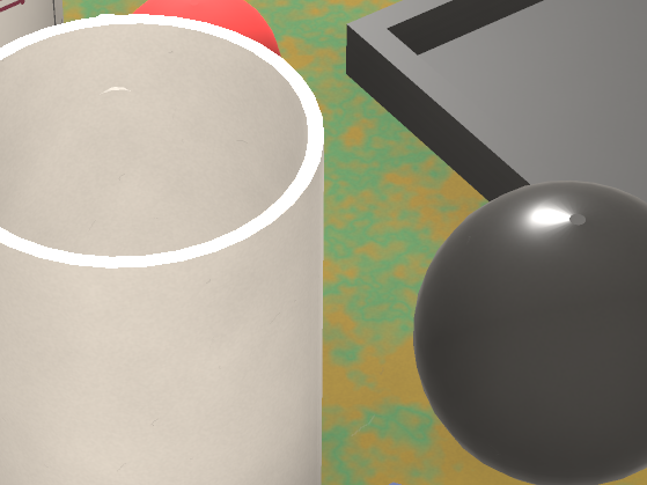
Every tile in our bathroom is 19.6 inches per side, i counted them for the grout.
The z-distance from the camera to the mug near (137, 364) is 19.5 inches.
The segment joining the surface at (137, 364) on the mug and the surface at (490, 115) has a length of 7.9 inches.
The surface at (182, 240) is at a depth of 22.5 inches.
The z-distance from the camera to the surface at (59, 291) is 19.1 inches.
